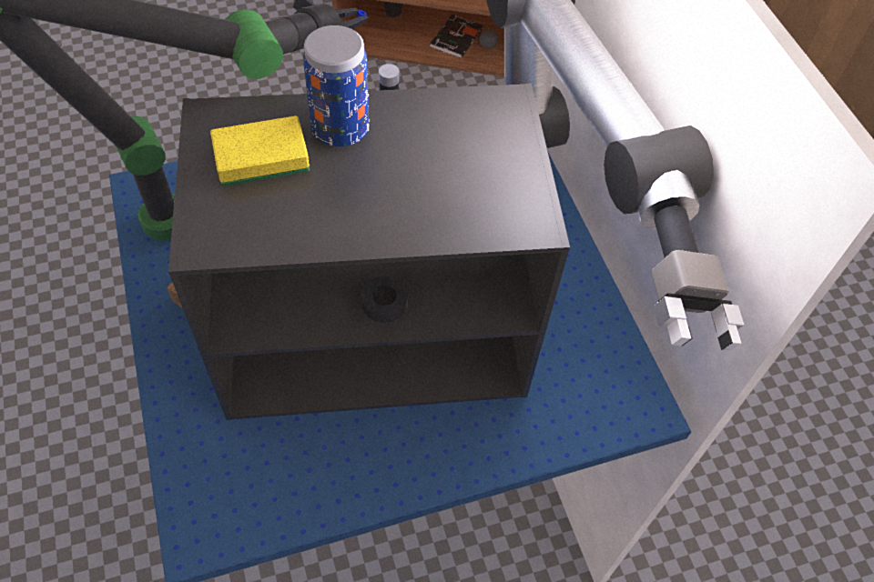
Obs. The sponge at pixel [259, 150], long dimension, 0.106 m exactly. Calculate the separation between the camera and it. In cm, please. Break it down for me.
True size ≈ 10.6 cm, as given
Edges: (215, 158), (304, 142)
Apparent size = √((304 − 215)² + (158 − 142)²) = 90 px
Focal length ≈ 850 px
Depth = focal length × true size ÷ apparent size = 850 × 10.6 ÷ 90 = 100.1 cm
